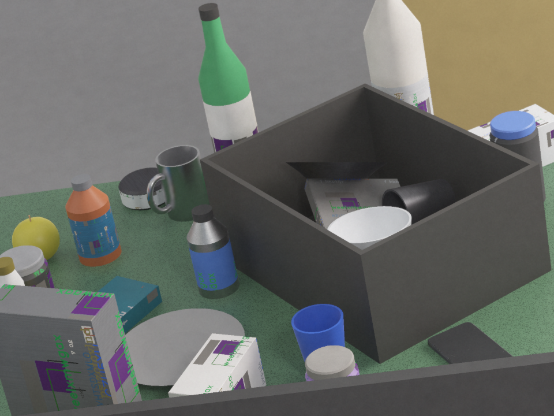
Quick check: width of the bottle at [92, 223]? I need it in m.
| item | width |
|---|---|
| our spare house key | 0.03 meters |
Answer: 0.06 meters
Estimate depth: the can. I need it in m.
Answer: 2.79 meters
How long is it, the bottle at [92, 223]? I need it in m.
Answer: 0.14 meters
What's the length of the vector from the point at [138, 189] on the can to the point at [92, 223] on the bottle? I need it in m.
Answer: 0.17 meters
